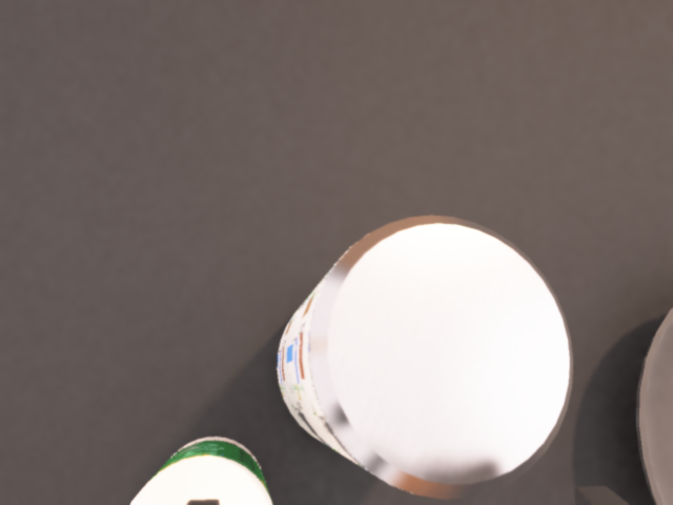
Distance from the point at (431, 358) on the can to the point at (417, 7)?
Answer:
0.235 metres.
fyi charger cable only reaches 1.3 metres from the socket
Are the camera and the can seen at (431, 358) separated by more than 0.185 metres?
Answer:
Nope.
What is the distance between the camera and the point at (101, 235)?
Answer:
0.231 metres.
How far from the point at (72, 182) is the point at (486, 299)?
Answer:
0.192 metres.
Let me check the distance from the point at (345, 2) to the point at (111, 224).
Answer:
0.173 metres.
